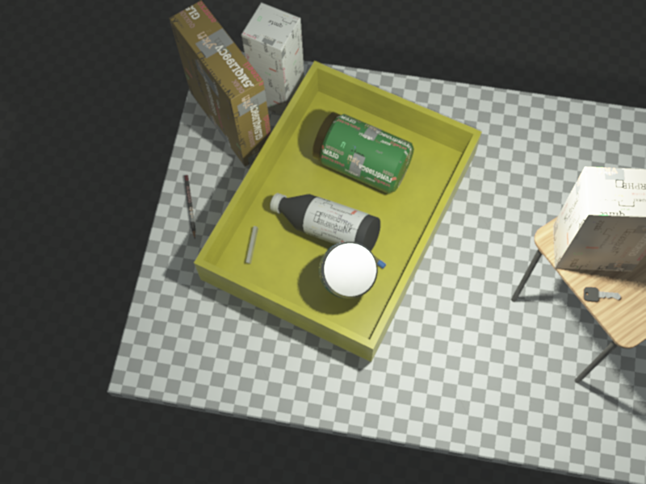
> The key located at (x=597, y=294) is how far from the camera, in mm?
1167 mm
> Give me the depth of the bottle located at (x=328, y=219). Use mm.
1399 mm
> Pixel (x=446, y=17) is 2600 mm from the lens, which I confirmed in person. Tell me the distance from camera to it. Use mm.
2600 mm
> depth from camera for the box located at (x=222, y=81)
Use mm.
1418 mm
